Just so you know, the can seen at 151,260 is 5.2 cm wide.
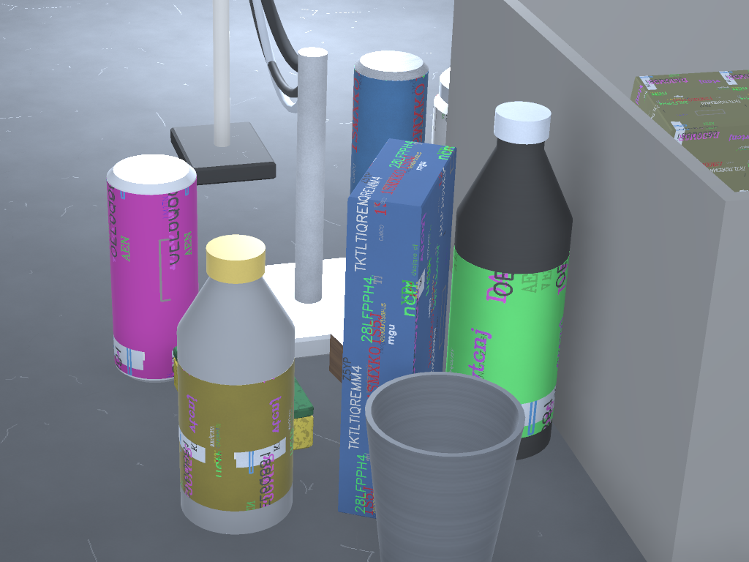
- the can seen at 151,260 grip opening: 5.2 cm
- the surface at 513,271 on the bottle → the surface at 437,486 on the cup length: 15.4 cm
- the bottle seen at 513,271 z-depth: 86.5 cm
